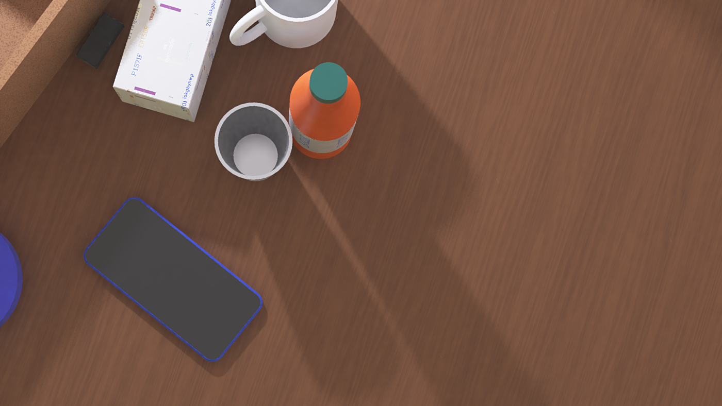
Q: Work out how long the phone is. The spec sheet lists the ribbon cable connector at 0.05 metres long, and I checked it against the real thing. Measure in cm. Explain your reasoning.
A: Distance from the camera ≈ 128.4 cm
Endpoints: (105, 224), (240, 333)
Size in pixels = √((240 − 105)² + (333 − 224)²) = 174 px
Focal length ≈ 1390 px
Real size = distance from the camera × size in pixels / focal length = 128.4 × 174 / 1390 = 16.1 cm
